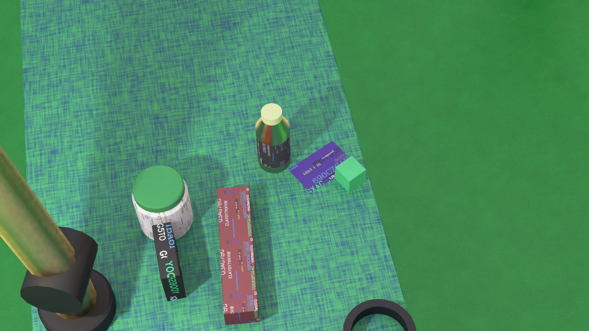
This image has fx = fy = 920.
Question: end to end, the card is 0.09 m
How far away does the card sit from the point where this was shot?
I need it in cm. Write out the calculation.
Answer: Physical span ≈ 9.0 cm (from the question)
Opposite edges: (299, 181), (343, 151)
Span in pixels = √((343 − 299)² + (181 − 151)²) = 53 px
Distance = focal length × physical span / span in pixels = 920 × 9.0 / 53 = 156.2 cm
